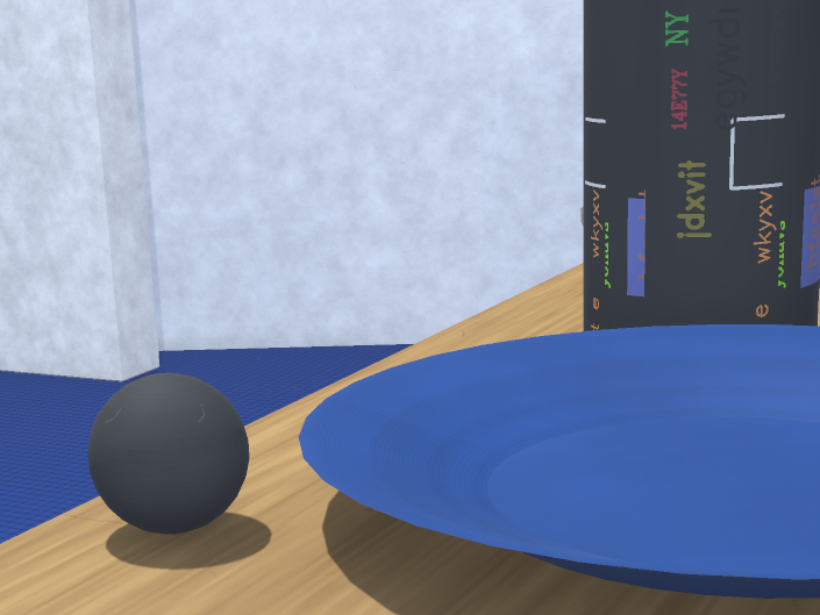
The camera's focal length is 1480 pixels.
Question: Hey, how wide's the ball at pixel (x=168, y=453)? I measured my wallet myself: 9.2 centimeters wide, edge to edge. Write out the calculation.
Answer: Distance from the camera ≈ 35.5 cm
Opposite edges: (88, 453), (248, 453)
Size in the image = 248 - 88 = 160 px
Actual size = distance from the camera × size in the image / focal length = 35.5 × 160 / 1480 = 3.8 cm
